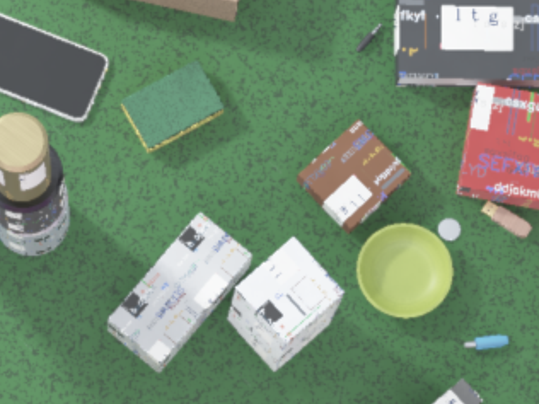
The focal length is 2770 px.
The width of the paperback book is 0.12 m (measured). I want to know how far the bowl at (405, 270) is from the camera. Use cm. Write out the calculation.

True size ~ 9.1 cm
Edge pixels: (357, 270), (451, 270)
Apparent size = 451 - 357 = 94 px
Distance from the camera = focal length * true size / apparent size = 2770 * 9.1 / 94 = 268.2 cm
